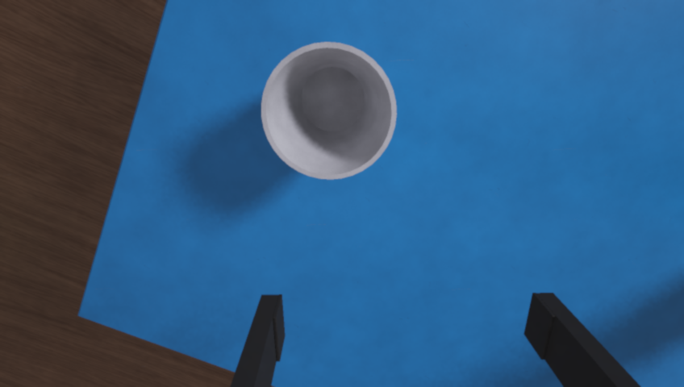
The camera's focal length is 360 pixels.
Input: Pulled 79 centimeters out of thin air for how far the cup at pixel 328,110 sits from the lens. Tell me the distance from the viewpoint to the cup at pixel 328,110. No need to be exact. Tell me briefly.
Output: About 29 centimeters from the camera.
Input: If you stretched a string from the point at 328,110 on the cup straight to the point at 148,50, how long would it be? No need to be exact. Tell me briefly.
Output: About 103 centimeters.
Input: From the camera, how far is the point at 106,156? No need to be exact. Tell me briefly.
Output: Close to 119 centimeters.
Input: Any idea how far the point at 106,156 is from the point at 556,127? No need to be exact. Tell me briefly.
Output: Around 132 centimeters.
